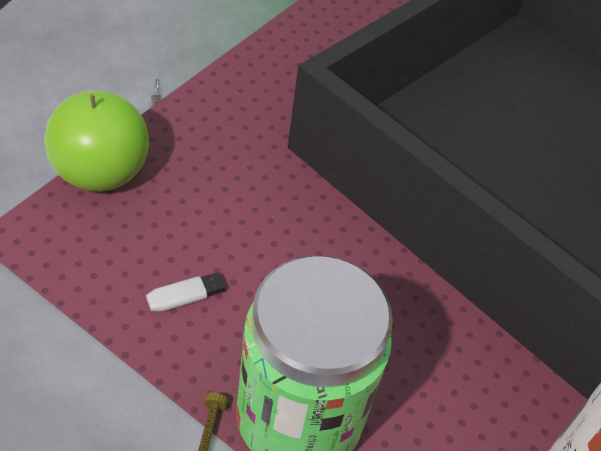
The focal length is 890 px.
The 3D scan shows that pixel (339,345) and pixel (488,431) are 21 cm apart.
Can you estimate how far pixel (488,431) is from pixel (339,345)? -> 21 cm
